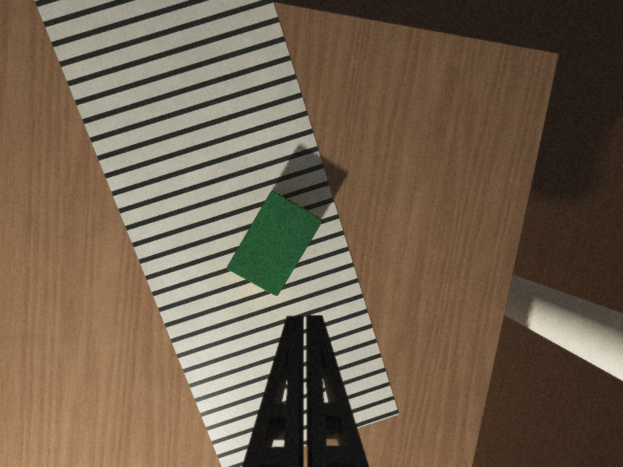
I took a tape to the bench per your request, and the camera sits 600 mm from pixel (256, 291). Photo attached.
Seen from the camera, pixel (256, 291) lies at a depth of 600 mm.
